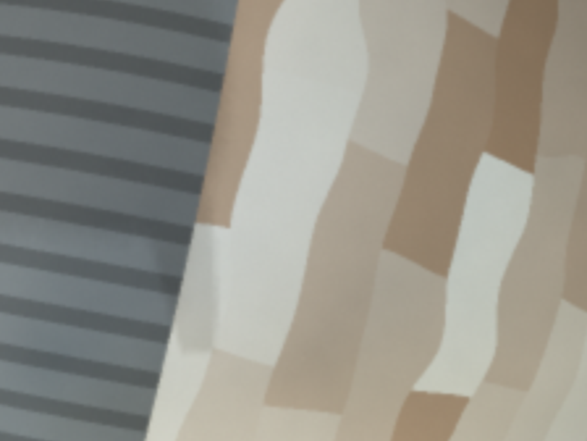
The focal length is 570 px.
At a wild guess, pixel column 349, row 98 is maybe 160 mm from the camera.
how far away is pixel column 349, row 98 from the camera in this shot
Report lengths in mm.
About 136 mm.
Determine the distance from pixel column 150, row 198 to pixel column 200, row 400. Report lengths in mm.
About 51 mm.
